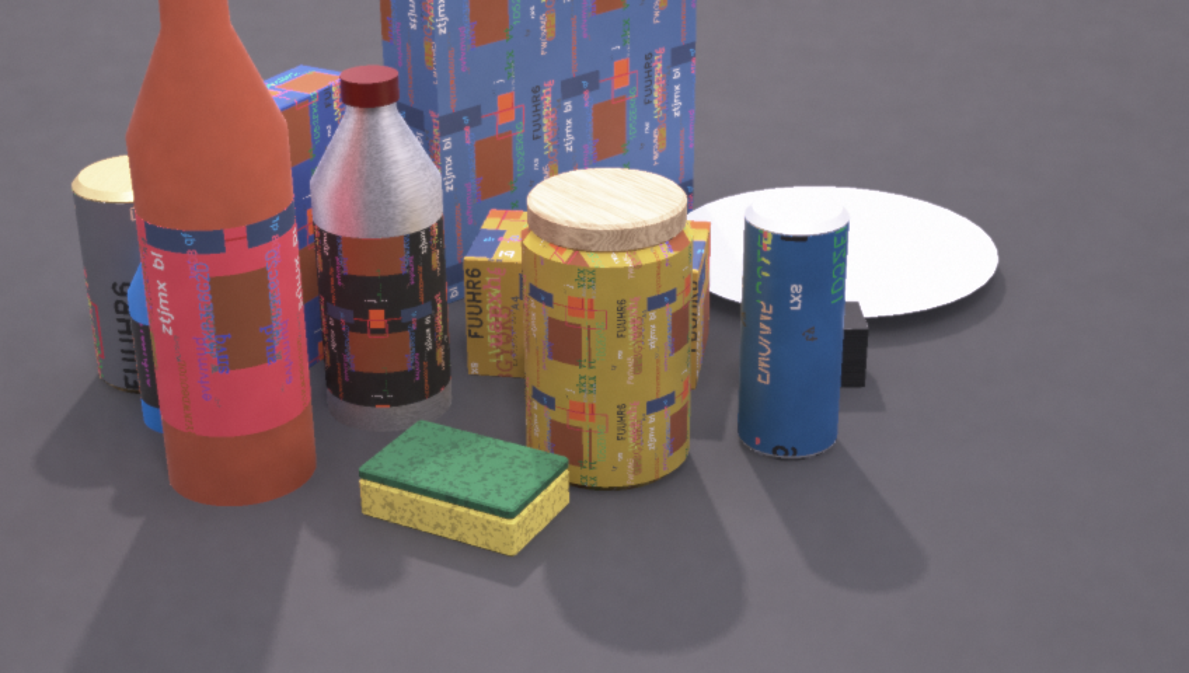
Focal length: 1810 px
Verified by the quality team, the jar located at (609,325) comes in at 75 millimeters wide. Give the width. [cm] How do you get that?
True size: about 7.5 cm (given)
There's nothing to calculate: the width is 7.5 cm.
